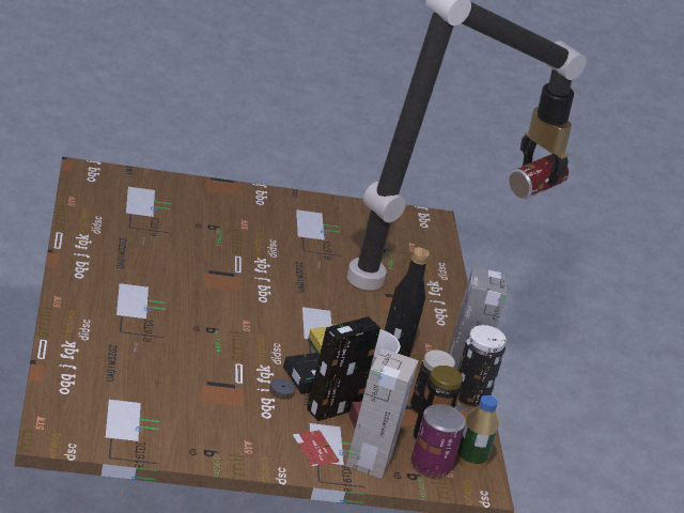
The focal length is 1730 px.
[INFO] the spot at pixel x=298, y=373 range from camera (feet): 10
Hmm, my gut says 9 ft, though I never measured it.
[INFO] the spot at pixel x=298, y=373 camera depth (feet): 10
